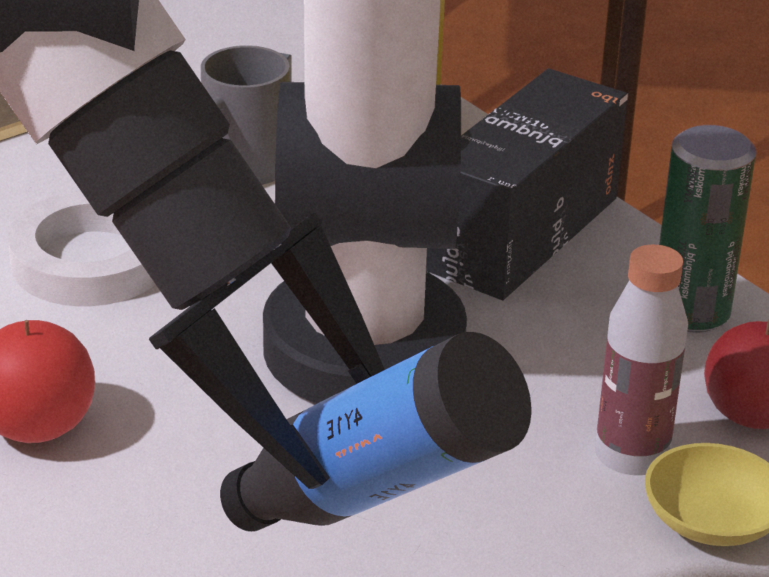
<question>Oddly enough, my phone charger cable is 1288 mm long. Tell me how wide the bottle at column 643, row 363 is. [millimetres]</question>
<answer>Roughly 44 mm.</answer>
